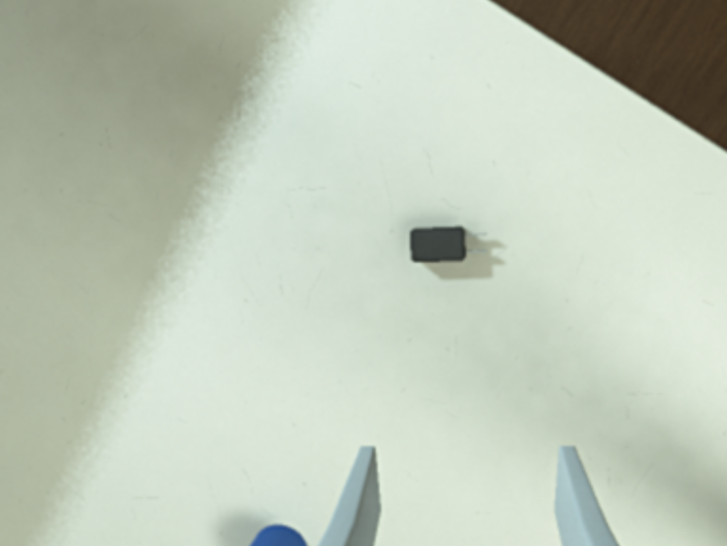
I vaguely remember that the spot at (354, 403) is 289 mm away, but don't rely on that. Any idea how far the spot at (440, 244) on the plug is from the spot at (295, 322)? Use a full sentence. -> Between the spot at (440, 244) on the plug and the spot at (295, 322), the distance is 141 mm.
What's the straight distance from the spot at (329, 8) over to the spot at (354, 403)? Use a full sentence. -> Between the spot at (329, 8) and the spot at (354, 403), the distance is 306 mm.
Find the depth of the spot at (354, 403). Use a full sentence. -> The z-distance from the camera to the spot at (354, 403) is 436 mm.
